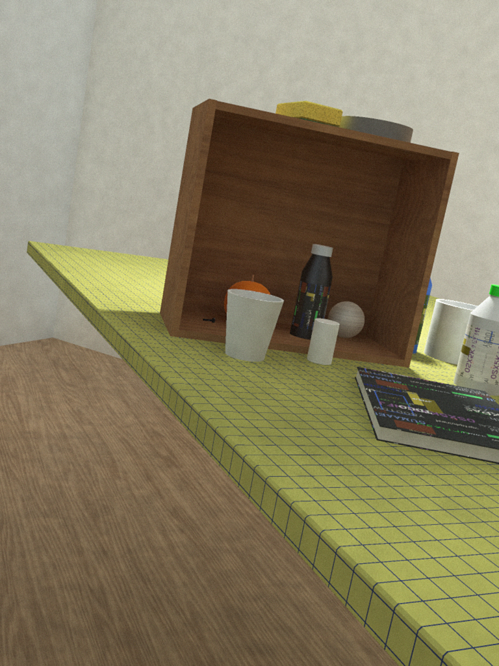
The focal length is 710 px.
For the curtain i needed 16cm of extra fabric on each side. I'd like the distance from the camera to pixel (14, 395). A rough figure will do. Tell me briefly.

The z-distance from the camera to pixel (14, 395) is 325cm.

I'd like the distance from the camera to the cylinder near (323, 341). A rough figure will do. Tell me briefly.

In camera coordinates, the cylinder near (323, 341) has a depth of 93cm.

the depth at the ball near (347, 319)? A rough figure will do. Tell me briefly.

Along the camera's viewing axis, the ball near (347, 319) is 107cm out.

